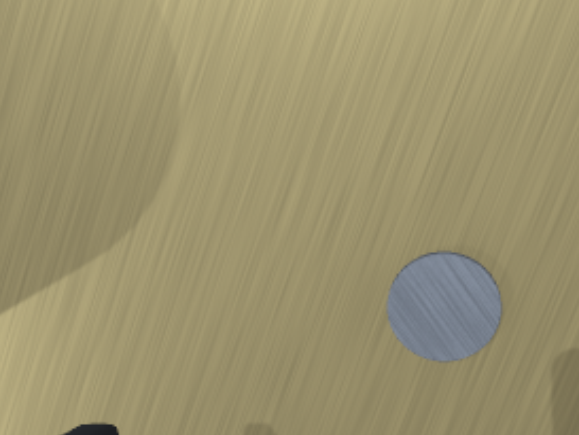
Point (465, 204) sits 22.2 cm from the camera.
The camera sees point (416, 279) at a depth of 22.7 cm.
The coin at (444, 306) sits 22.8 cm from the camera.
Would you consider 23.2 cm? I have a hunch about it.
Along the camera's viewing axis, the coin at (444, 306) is 22.8 cm out.
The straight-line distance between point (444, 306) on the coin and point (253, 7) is 7.8 cm.
